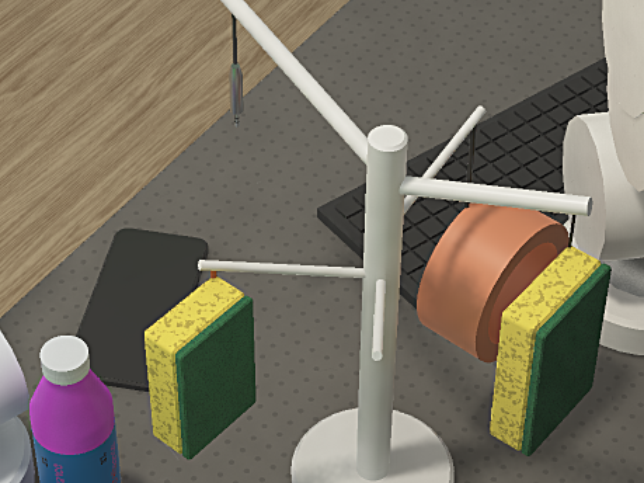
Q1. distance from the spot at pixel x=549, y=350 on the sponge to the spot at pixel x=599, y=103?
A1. about 55.4 cm

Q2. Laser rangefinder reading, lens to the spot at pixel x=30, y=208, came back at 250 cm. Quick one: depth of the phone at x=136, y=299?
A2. about 143.3 cm

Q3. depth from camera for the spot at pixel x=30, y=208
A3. 250 cm

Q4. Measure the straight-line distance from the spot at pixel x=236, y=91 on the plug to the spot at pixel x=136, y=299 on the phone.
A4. about 24.5 cm

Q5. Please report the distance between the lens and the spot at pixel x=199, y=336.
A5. about 110.2 cm

